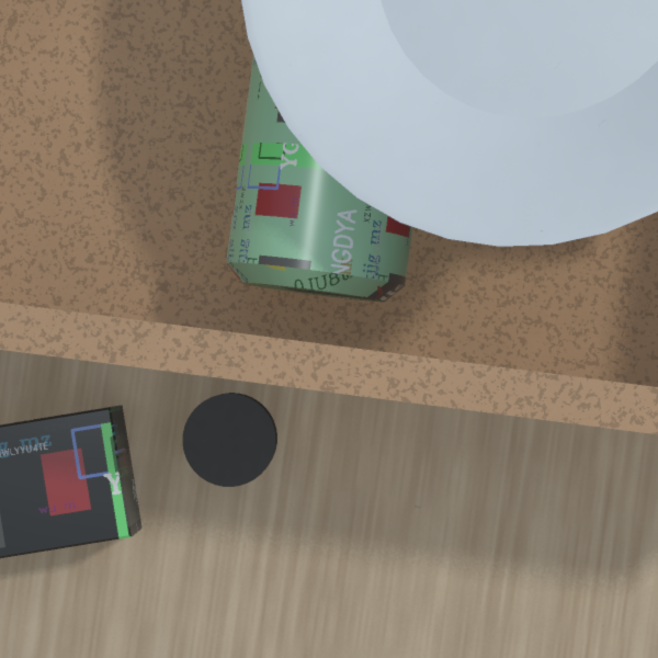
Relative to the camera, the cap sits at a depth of 64.4 cm.
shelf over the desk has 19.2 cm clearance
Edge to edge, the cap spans 3.3 cm.
